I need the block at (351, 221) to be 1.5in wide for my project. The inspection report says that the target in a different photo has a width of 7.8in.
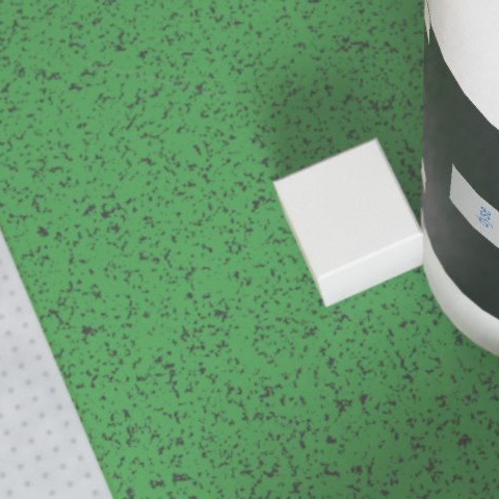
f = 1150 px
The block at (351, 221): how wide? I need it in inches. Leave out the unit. 1.2
